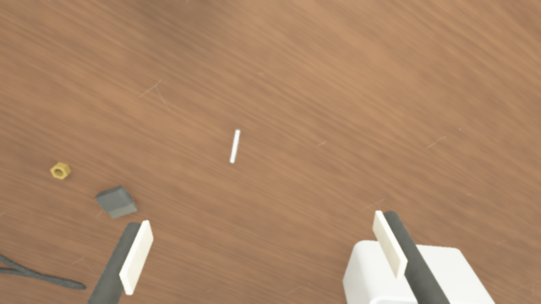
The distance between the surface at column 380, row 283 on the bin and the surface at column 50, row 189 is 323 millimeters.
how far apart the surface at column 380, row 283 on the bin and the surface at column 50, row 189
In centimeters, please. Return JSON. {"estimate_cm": 32.3}
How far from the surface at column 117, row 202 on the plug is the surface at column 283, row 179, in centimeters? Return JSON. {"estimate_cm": 15.8}
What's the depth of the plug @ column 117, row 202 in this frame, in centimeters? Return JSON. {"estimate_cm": 30.3}
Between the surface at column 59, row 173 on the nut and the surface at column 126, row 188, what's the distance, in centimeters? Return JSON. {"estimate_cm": 5.9}
